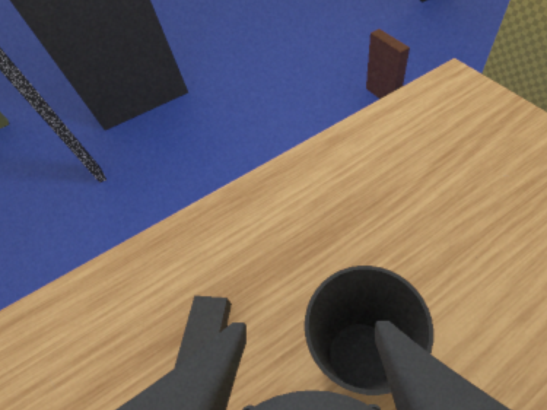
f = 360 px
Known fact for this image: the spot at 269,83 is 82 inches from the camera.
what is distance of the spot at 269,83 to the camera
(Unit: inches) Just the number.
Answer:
82
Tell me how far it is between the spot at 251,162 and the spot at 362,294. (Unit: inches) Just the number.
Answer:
58.5
